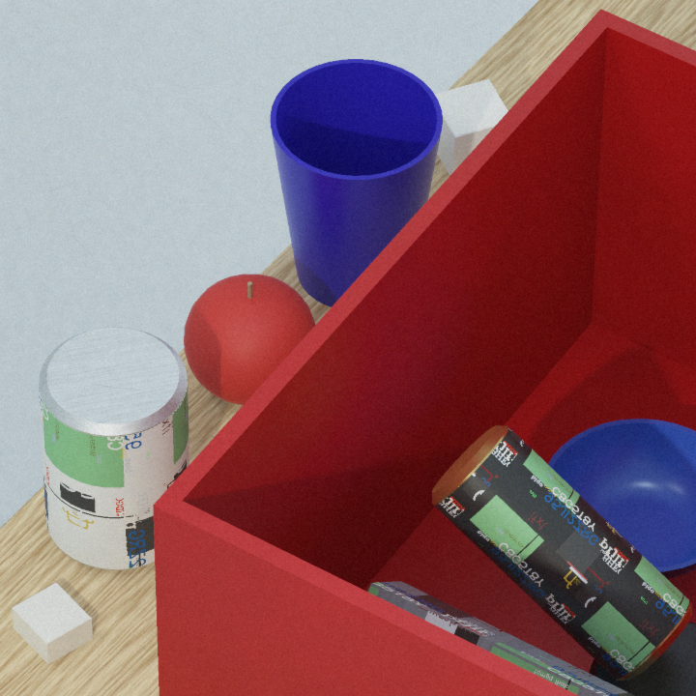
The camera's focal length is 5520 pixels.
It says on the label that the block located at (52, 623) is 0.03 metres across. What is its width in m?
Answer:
0.03 metres
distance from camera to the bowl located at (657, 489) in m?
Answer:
2.69 metres
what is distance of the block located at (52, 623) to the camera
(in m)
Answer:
2.61 metres
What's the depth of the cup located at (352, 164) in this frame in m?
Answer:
2.79 metres
